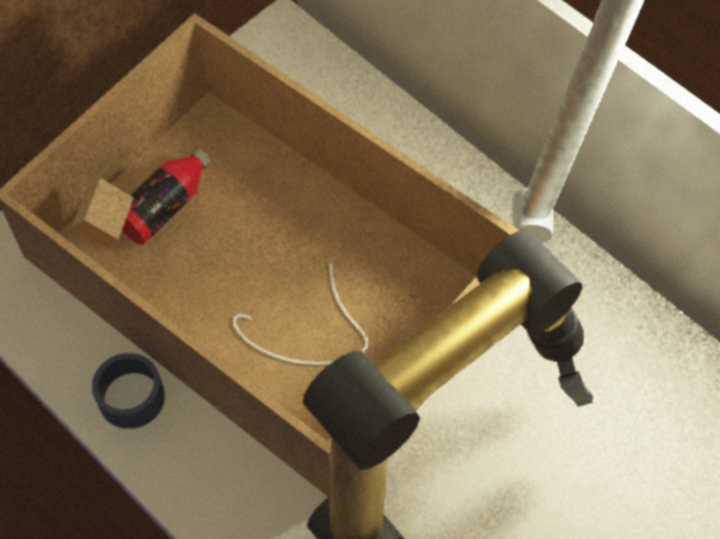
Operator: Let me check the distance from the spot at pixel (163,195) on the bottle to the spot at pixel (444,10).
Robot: About 0.48 m, straight-line.
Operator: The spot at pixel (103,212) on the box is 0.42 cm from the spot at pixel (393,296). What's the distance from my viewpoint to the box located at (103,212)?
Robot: The depth is 2.03 m.
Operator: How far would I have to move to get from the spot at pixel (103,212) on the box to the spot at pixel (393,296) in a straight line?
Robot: Roughly 0.42 m. The 0.42 cm figure must have the wrong number or unit.
